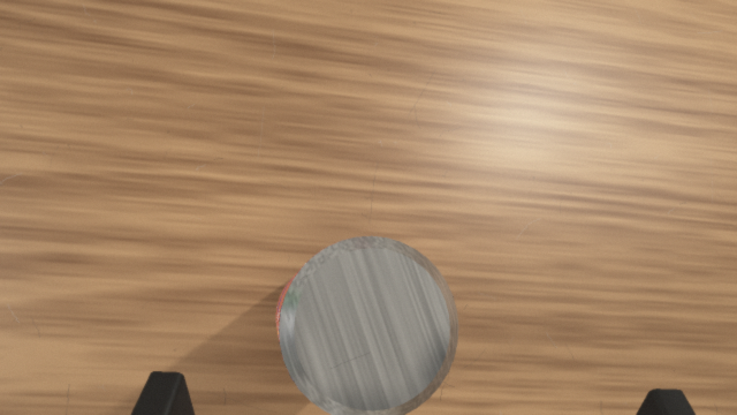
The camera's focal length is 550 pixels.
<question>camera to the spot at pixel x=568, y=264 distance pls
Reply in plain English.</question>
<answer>The depth of the spot at pixel x=568, y=264 is 31.3 cm.</answer>
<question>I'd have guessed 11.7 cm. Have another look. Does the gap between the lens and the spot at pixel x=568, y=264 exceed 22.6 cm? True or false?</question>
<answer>true</answer>
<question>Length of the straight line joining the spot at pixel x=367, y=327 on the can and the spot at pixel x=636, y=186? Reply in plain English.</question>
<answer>The segment joining the spot at pixel x=367, y=327 on the can and the spot at pixel x=636, y=186 has a length of 24.2 cm.</answer>
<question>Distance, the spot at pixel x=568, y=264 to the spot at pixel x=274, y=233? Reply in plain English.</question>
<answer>Straight-line distance, the spot at pixel x=568, y=264 to the spot at pixel x=274, y=233: 16.7 cm.</answer>
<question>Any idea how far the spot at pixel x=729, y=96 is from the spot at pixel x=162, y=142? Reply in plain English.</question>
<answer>Measured point to point, the spot at pixel x=729, y=96 and the spot at pixel x=162, y=142 are 34.7 cm apart.</answer>
